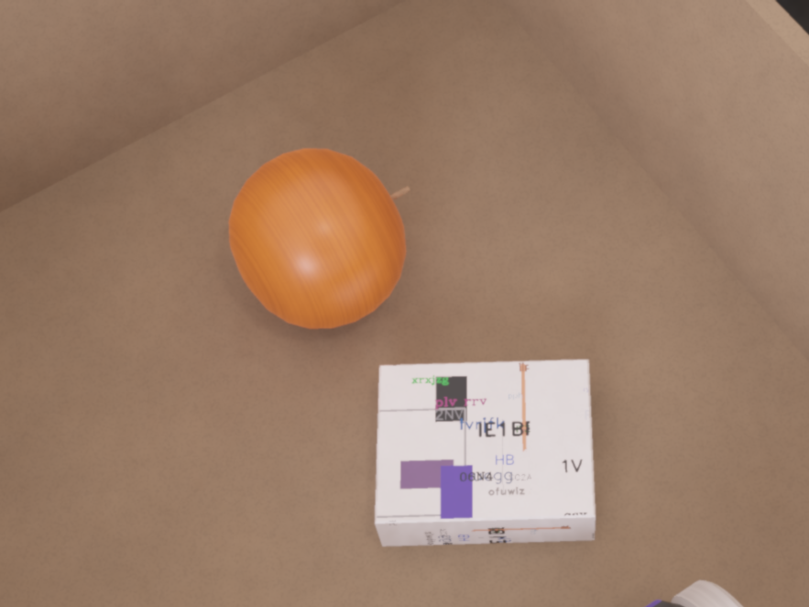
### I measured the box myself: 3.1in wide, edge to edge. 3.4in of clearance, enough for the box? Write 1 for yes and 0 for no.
1

